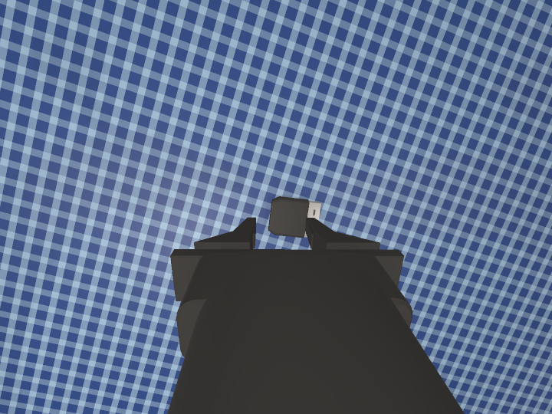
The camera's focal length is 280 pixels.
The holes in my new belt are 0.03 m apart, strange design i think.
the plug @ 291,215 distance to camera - 0.248 m
